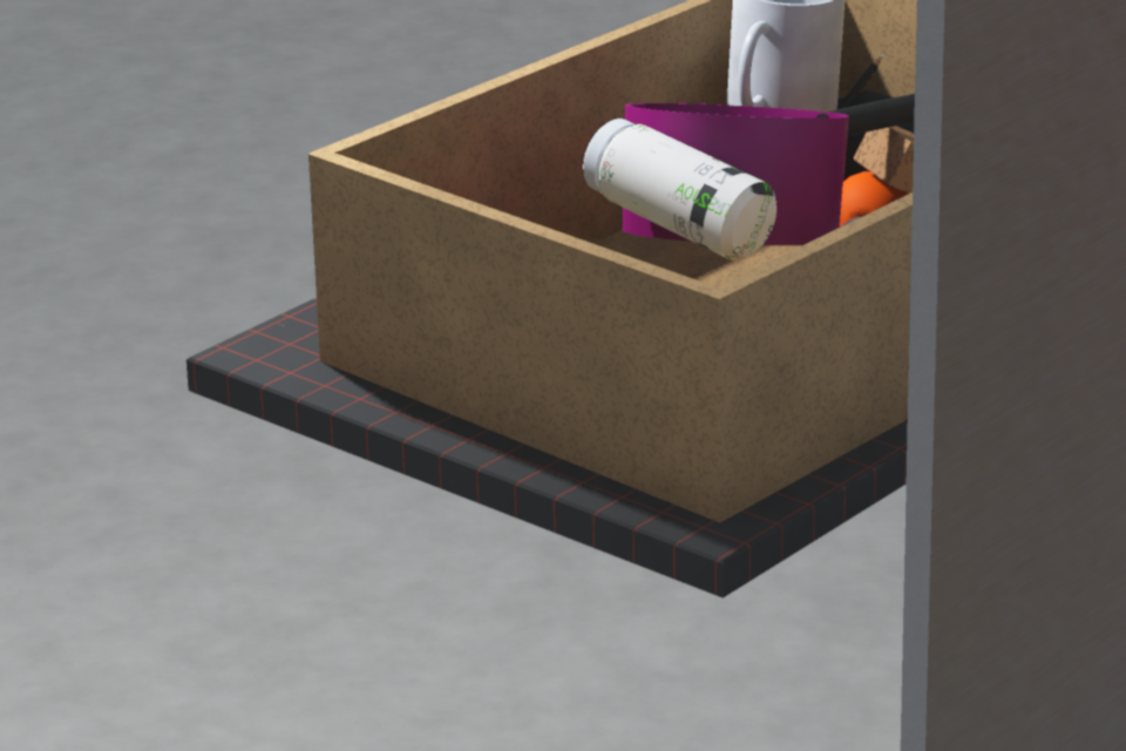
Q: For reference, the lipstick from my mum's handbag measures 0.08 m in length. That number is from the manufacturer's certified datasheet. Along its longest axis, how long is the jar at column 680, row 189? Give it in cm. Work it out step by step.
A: Depth ≈ 262.1 cm
Opposite edges: (590, 144), (769, 232)
Apparent size = √((769 − 590)² + (232 − 144)²) = 199 px
Focal length ≈ 3600 px
Real size = depth × apparent size ÷ focal length = 262.1 × 199 ÷ 3600 = 14.5 cm
